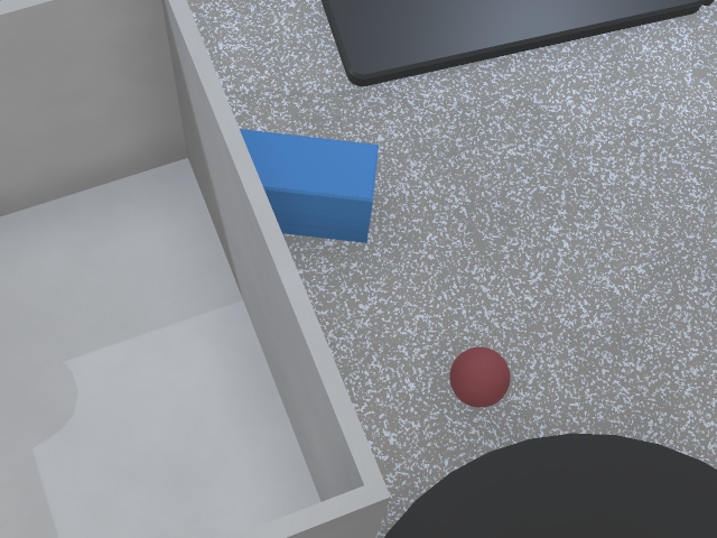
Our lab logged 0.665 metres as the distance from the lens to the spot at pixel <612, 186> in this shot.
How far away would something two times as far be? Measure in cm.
Going by the figure you gave, it's 133 cm.

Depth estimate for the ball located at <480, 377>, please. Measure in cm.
In camera coordinates, the ball located at <480, 377> has a depth of 58 cm.

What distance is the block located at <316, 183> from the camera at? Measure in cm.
Seen from the camera, the block located at <316, 183> lies at a depth of 59.5 cm.

